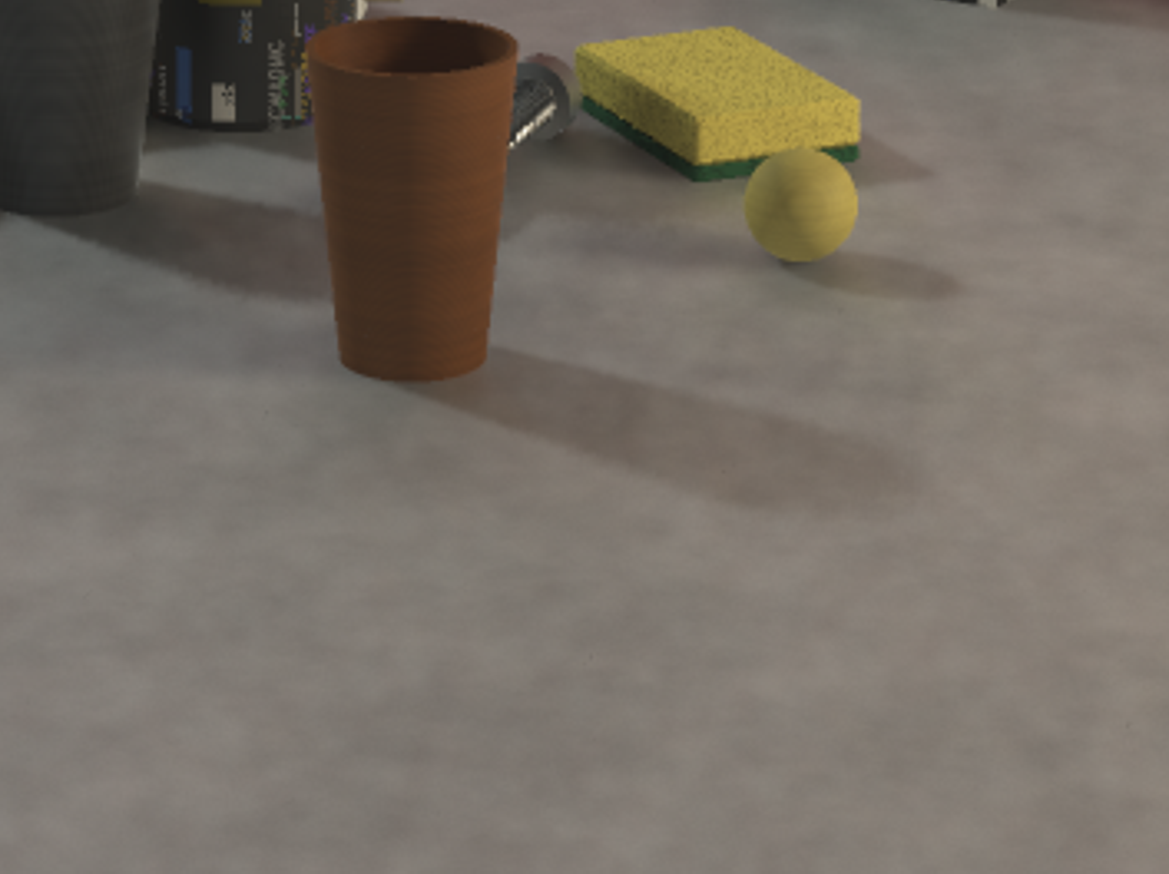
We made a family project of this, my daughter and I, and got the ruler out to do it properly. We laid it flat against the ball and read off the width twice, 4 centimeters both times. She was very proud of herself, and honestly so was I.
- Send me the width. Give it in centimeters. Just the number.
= 4
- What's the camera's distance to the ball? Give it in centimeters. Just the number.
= 175
